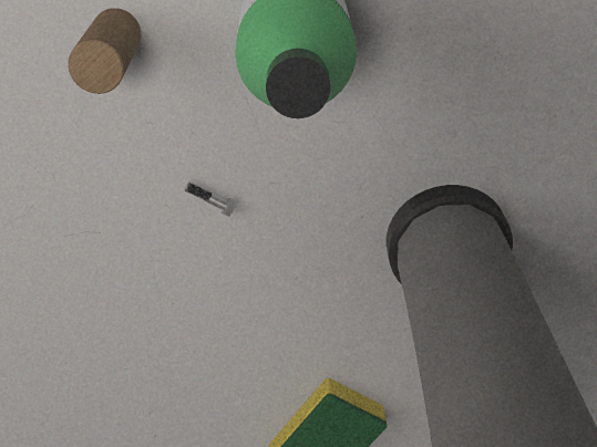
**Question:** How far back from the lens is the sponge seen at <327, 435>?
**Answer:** approx. 67.5 centimeters

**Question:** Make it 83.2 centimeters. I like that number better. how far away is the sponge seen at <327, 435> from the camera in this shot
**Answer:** approx. 67.5 centimeters

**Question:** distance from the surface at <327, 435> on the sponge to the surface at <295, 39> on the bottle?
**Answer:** approx. 38.7 centimeters

